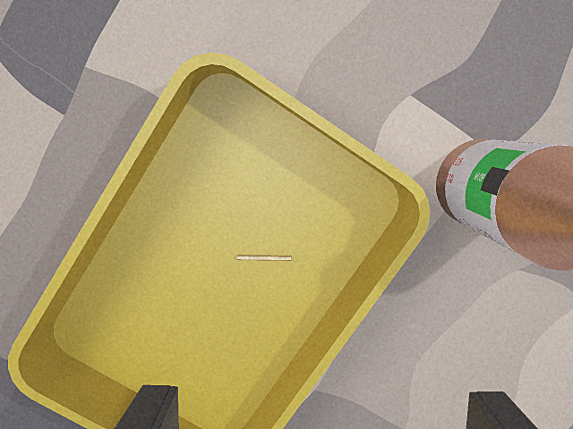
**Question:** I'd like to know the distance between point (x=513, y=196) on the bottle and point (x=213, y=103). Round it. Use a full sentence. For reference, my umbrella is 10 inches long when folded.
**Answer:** A straight line from point (x=513, y=196) on the bottle to point (x=213, y=103) would be 6 inches long.

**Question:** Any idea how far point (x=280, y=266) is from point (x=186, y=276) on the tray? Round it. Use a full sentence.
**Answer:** Point (x=186, y=276) on the tray and point (x=280, y=266) are 2 inches apart.

